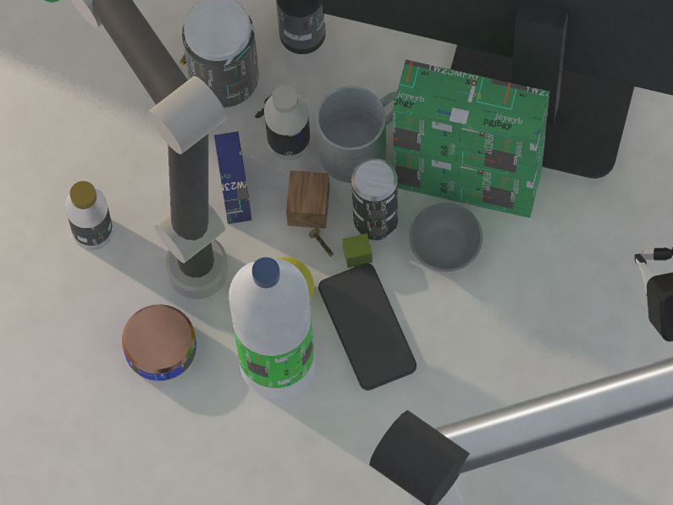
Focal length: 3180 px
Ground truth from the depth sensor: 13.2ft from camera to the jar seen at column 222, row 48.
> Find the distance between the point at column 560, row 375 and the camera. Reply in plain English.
The depth is 13.2ft.
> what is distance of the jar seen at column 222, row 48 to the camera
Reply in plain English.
I'll go with the given 13.2ft.
